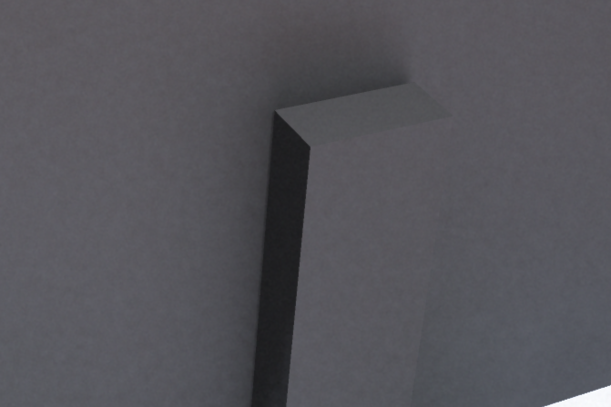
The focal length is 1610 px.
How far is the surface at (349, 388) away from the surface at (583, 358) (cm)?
15 centimeters
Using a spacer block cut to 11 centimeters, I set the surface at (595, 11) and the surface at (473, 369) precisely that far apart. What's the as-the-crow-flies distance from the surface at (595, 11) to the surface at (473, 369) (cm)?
11 centimeters
